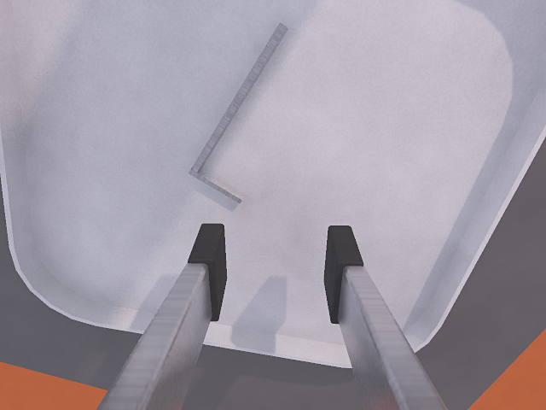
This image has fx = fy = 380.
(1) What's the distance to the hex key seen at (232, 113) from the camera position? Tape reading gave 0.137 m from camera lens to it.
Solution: 0.137 m
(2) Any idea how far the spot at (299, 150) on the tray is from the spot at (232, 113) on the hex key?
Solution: 0.029 m
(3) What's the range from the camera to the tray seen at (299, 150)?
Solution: 0.146 m
